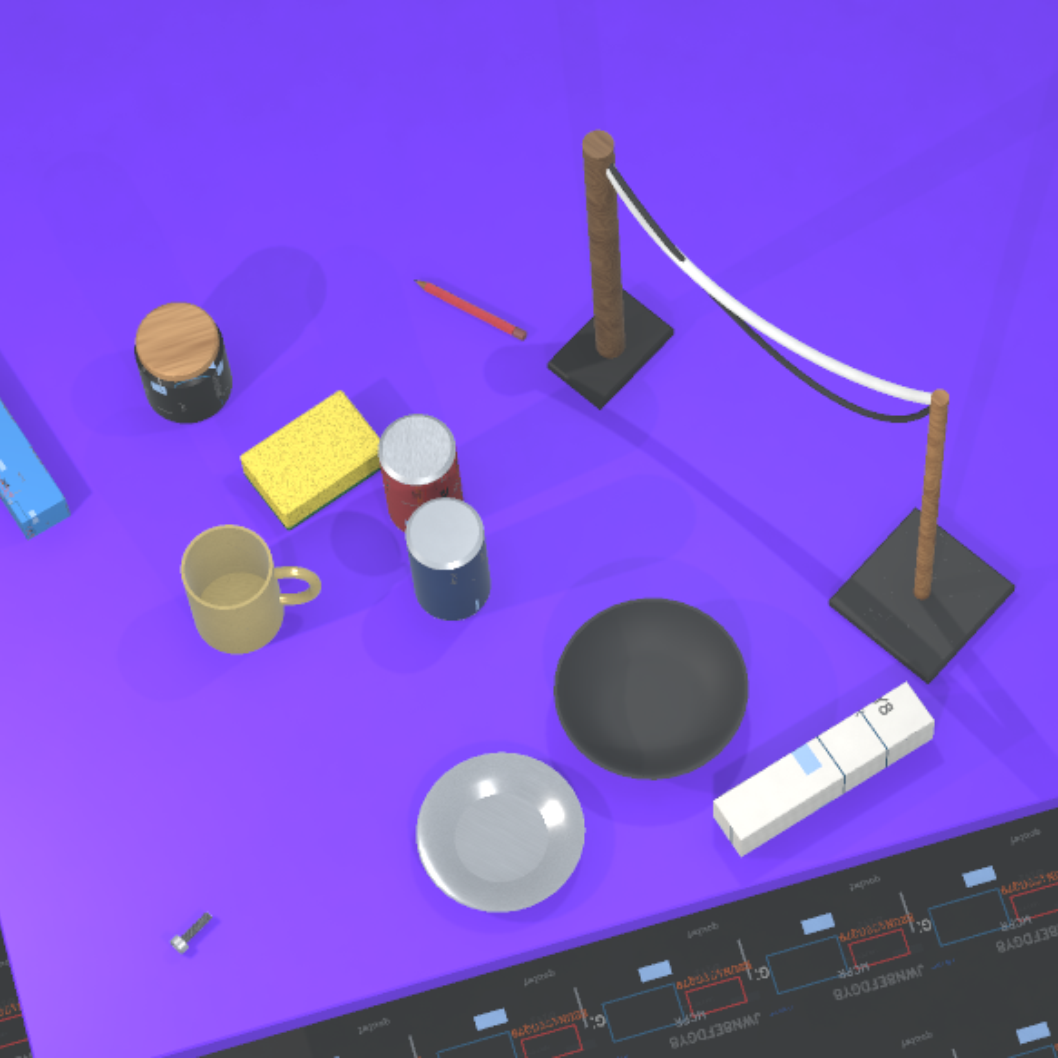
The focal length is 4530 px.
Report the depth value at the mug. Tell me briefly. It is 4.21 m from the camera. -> 4.21 m from the camera.
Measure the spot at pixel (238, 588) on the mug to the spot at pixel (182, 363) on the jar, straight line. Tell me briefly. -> 0.22 m
